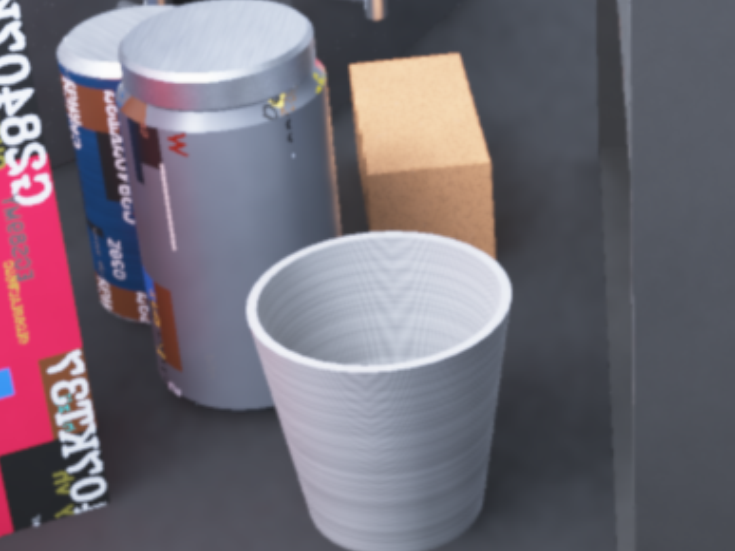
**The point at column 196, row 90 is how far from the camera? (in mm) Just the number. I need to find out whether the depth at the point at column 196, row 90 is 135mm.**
653

